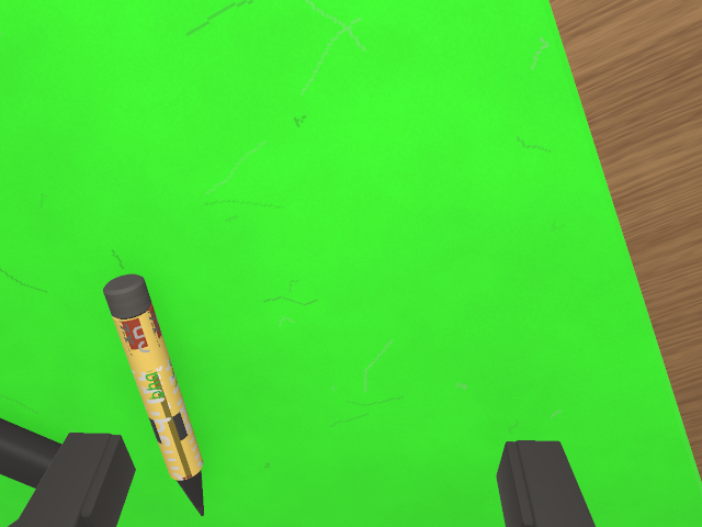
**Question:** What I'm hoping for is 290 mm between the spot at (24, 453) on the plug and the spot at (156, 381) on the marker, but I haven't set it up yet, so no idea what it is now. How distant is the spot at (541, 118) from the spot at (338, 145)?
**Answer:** Roughly 57 mm

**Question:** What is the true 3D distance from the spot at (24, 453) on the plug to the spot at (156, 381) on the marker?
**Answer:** Roughly 68 mm

